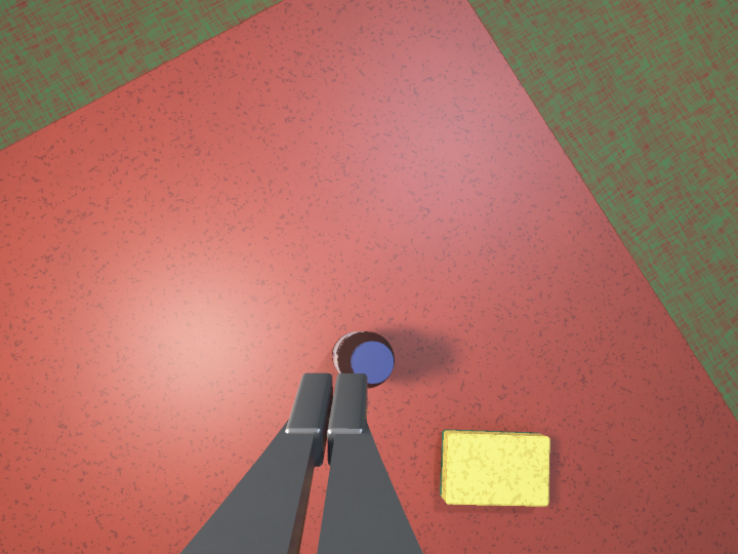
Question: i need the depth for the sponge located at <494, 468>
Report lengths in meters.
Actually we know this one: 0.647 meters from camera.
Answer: 0.647

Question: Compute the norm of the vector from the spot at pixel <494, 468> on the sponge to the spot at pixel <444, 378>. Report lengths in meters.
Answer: 0.111

